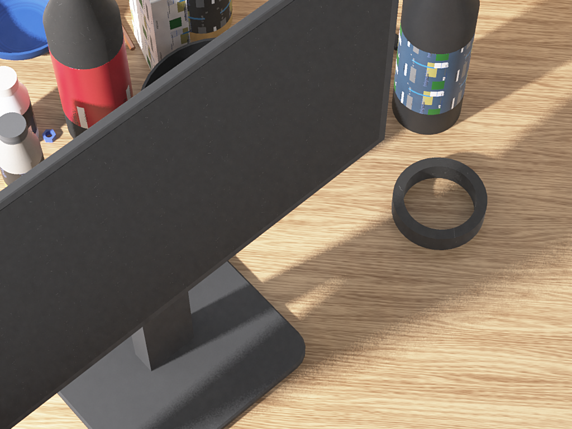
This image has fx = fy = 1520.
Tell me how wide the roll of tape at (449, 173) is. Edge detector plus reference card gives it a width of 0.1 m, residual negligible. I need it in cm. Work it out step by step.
Physical span ~ 10.0 cm (your figure)
No estimate is needed, so the answer is 10.0 cm.
